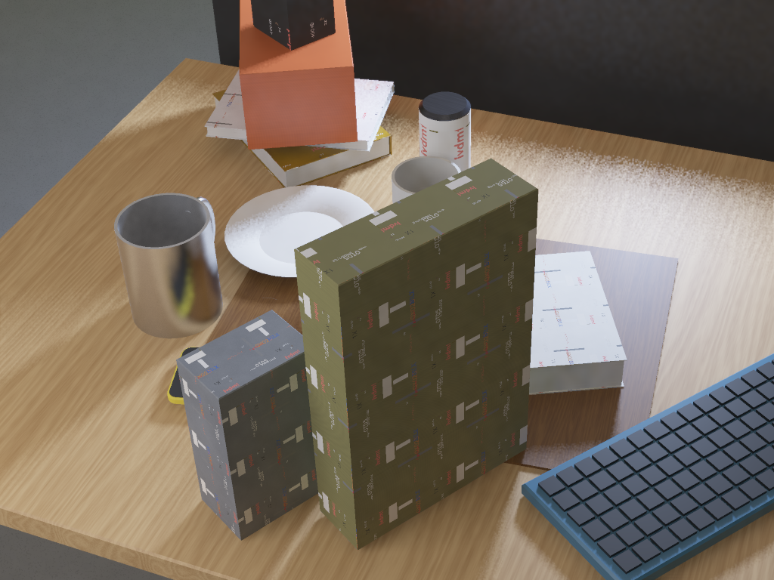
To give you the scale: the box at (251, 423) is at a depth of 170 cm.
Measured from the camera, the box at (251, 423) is 170 cm away.
